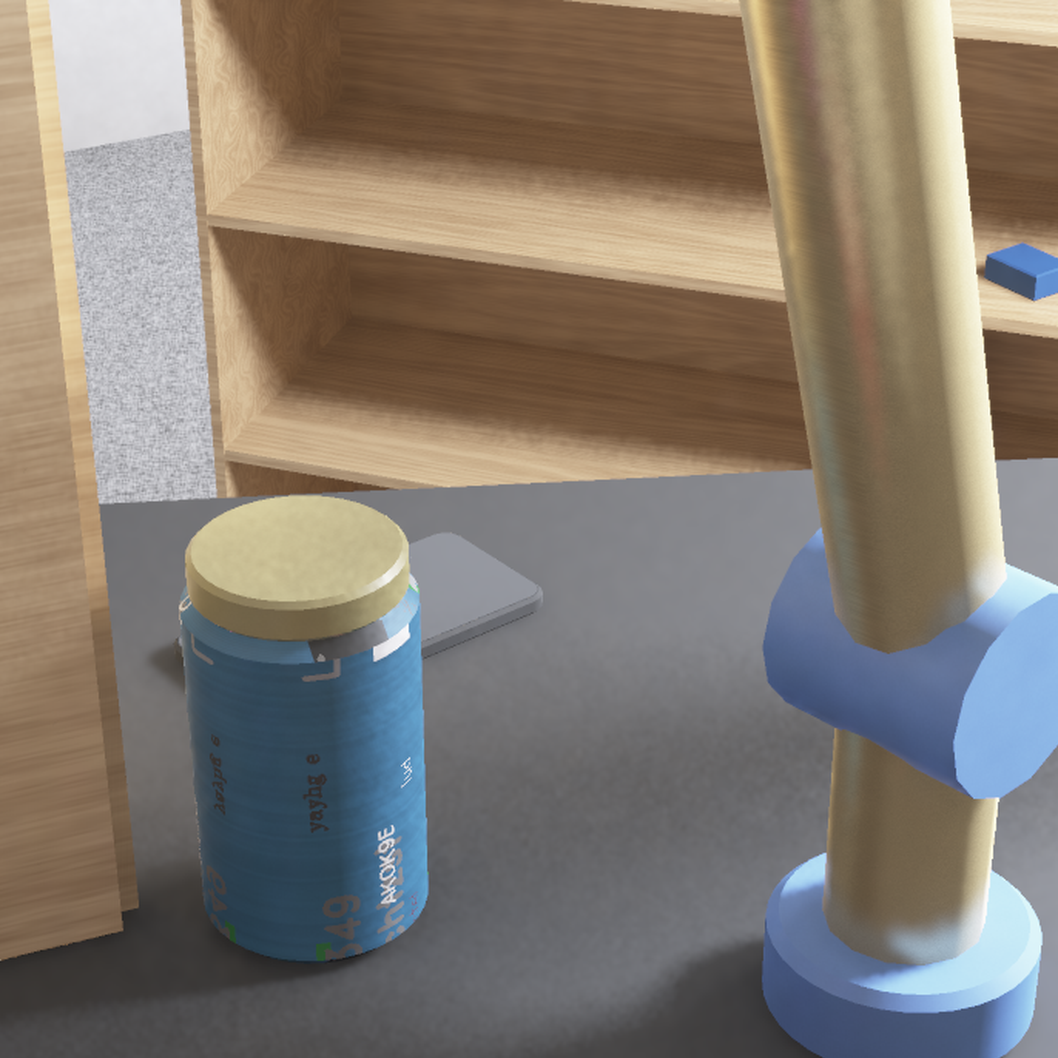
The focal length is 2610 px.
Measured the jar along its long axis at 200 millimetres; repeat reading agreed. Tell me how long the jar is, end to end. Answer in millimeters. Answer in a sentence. The stated value is 200 millimetres.
